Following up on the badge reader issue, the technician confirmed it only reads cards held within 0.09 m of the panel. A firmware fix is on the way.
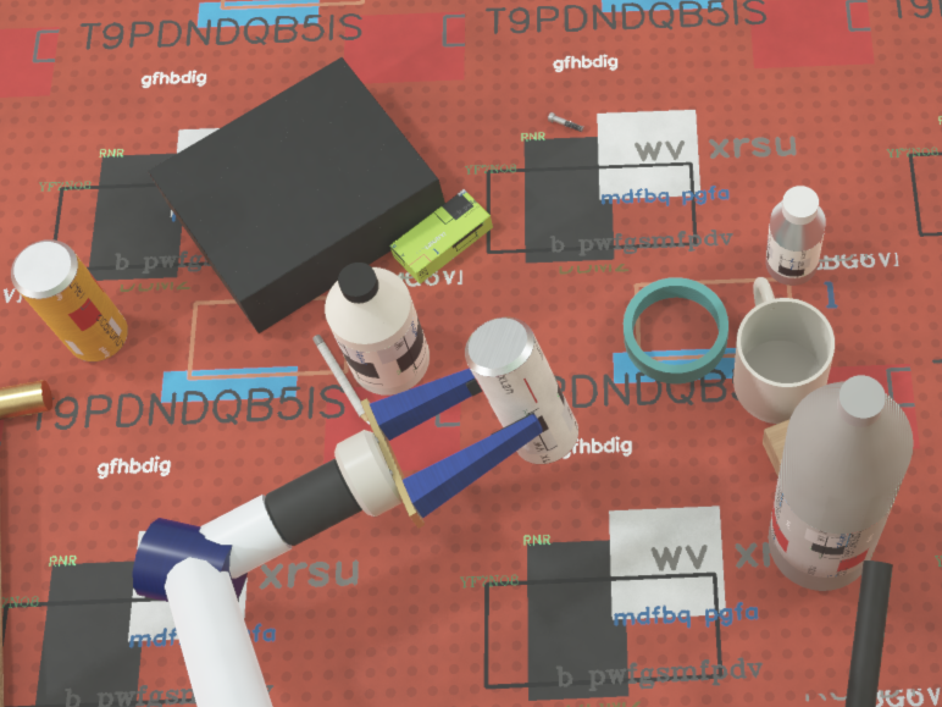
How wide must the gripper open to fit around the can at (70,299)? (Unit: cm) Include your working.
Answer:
Depth ≈ 126.3 cm
Endpoints: (45, 321), (95, 280)
Size in pixels = √((95 − 45)² + (321 − 280)²) = 65 px
Focal length ≈ 1550 px
True size = depth × size in pixels ÷ focal length = 126.3 × 65 ÷ 1550 = 5.3 cm
